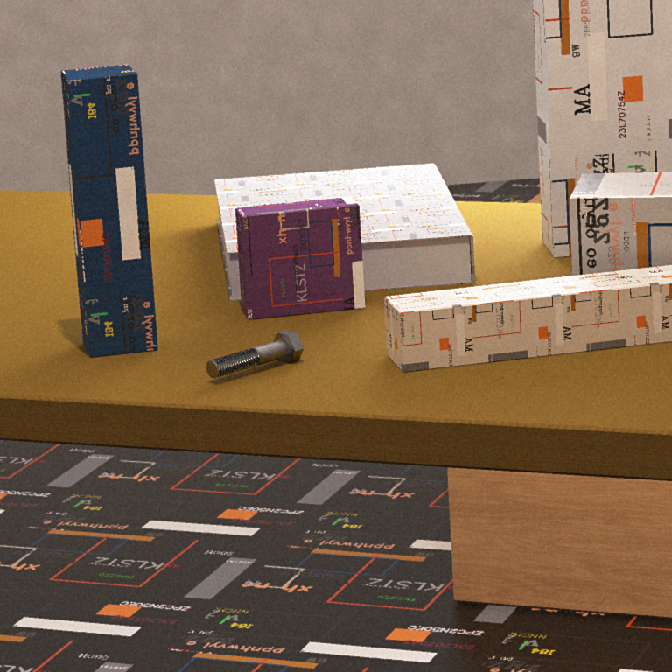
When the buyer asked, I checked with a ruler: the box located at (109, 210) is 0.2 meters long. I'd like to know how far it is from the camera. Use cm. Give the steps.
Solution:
Actual span ~ 20.0 cm (as stated)
Opposite edges: (98, 67), (121, 353)
Span in pixels = sqrt((121 - 98)**2 + (353 - 67)**2) = 287 px
Focal length ~ 3020 px
Depth = focal length * actual span / span in pixels = 3020 * 20.0 / 287 = 210.5 cm
